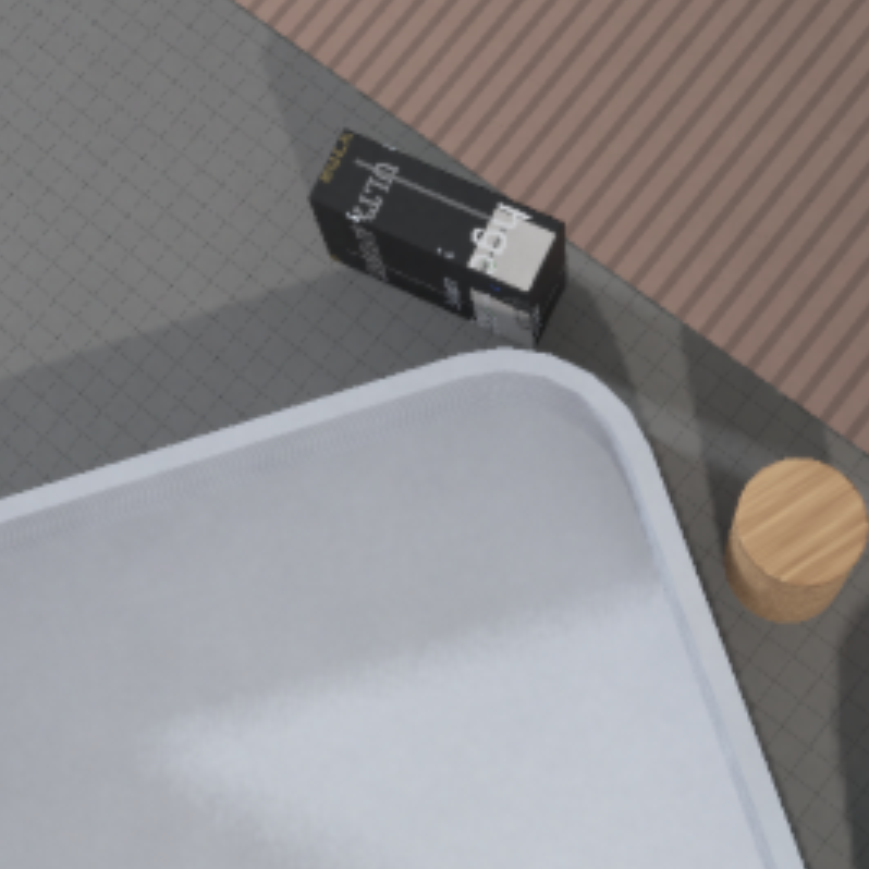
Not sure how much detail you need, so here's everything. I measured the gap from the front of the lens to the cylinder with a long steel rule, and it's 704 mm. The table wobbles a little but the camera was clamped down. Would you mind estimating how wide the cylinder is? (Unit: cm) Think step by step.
Depth ≈ 70.4 cm, as given
Edge pixels: (736, 512), (850, 569)
Apparent span = √((850 - 736)² + (569 - 512)²) = 127 px
Focal length ≈ 2230 px
Physical span = depth · apparent span / focal length = 70.4 · 127 / 2230 = 4.0 cm
